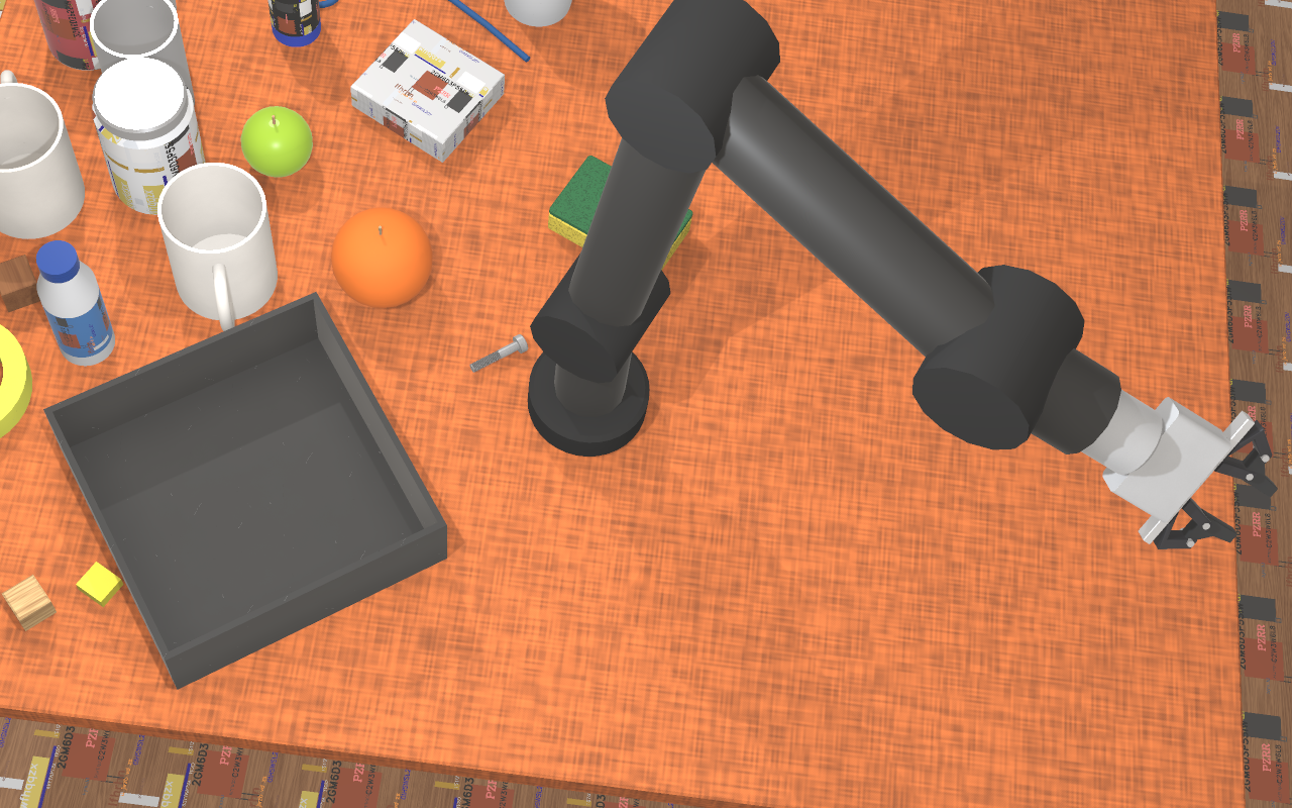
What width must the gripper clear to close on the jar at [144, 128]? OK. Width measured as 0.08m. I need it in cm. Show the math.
True size = 8.0 cm (given)
So the width is 8.0 cm.
